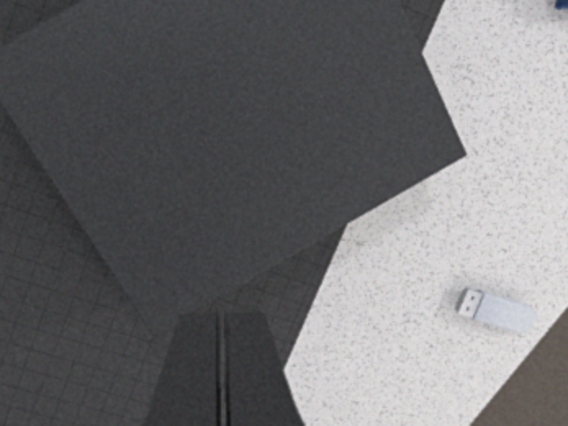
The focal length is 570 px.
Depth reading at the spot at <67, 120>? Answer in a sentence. The spot at <67, 120> sits about 20.9 centimeters away.
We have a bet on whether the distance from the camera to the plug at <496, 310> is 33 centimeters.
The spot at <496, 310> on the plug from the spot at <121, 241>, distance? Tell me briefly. Roughly 20.1 centimeters.
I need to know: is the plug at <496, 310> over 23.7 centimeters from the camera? yes
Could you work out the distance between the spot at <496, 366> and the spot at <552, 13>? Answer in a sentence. That's roughly 18.7 centimeters.
